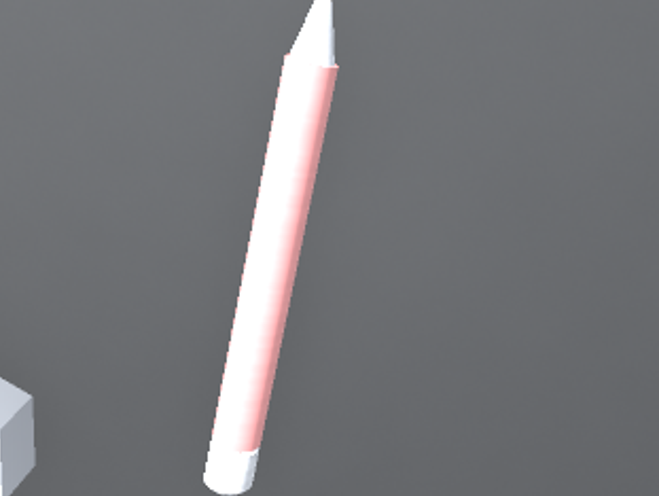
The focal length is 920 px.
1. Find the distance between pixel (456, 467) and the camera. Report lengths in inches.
7.2
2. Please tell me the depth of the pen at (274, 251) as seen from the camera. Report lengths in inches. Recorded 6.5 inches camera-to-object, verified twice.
6.5
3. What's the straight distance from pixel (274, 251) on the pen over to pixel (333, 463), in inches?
1.9
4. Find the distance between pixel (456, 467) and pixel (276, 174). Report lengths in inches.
2.7
